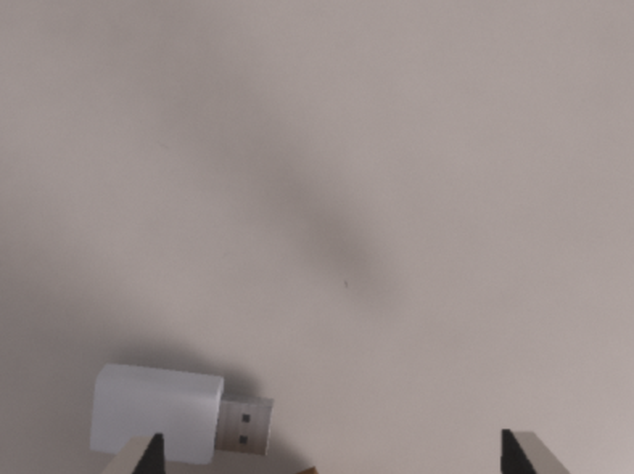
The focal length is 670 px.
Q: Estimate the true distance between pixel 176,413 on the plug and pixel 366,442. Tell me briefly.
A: Somewhere around 4.5 cm.
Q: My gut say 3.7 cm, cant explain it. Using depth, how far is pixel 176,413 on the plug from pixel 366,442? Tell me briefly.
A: Around 4.5 cm.
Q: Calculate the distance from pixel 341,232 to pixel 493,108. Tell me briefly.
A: Somewhere around 4.3 cm.
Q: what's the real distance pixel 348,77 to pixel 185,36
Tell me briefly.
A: My estimate is 3.6 cm.
